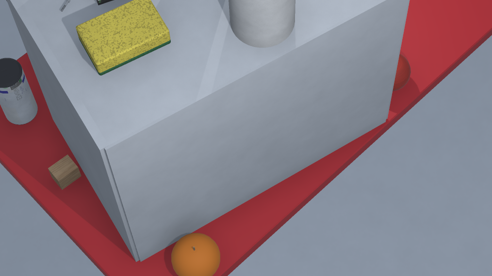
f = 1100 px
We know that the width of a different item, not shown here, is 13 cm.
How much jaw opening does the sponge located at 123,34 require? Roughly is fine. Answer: Approx. 7 cm
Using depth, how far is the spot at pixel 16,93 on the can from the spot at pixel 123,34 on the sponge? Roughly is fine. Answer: Approx. 39 cm
